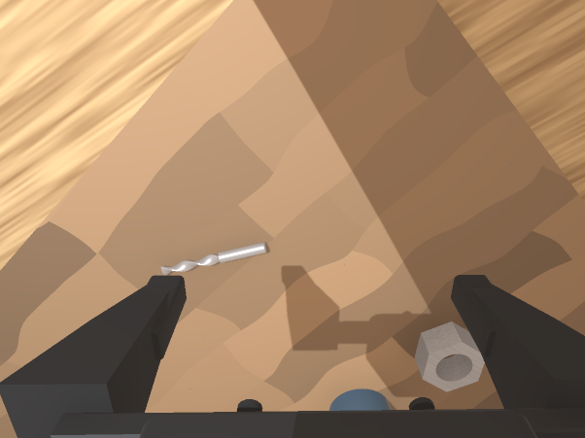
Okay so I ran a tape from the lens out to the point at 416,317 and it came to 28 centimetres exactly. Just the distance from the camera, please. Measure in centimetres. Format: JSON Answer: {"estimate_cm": 28}
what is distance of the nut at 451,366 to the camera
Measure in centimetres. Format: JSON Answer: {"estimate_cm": 29}
